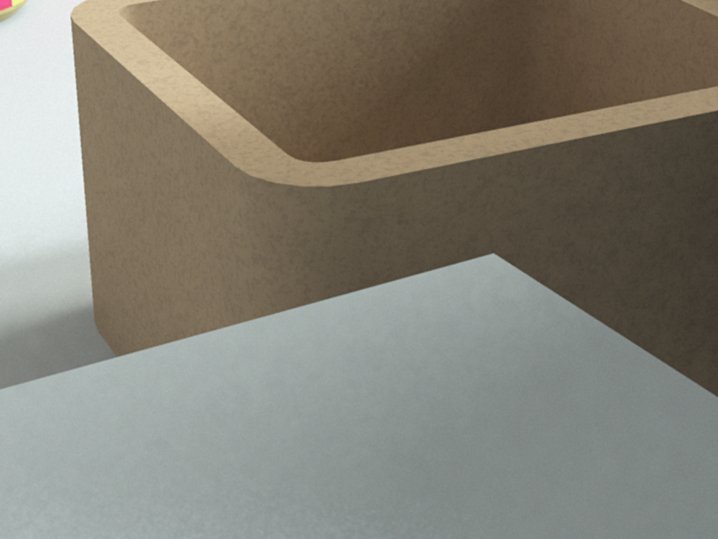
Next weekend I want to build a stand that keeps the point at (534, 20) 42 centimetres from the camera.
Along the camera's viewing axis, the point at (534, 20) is 33 centimetres out.
